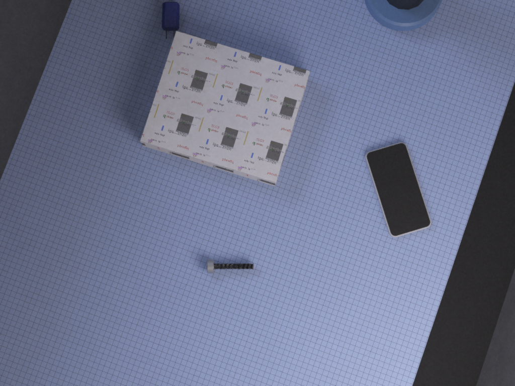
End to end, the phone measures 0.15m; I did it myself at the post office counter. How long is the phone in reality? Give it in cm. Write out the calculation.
Physical span: about 15.0 cm (as stated)
So the length is 15.0 cm.
